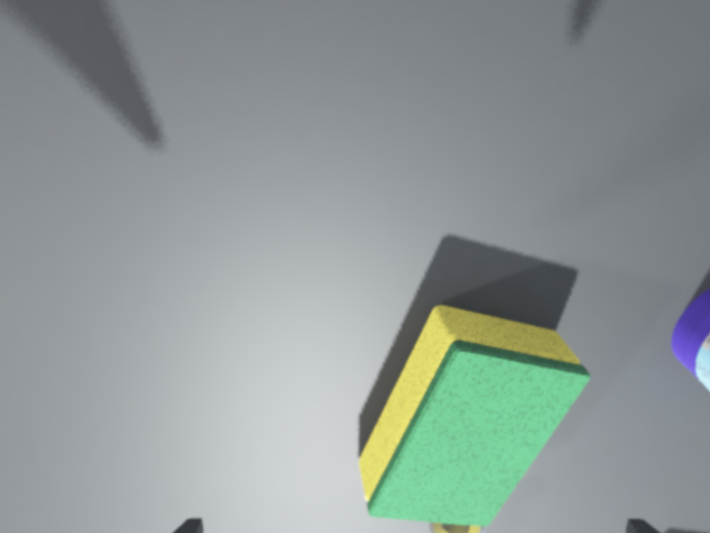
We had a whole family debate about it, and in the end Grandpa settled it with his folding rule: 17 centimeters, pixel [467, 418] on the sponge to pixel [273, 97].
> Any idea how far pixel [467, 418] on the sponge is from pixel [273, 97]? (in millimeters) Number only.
170
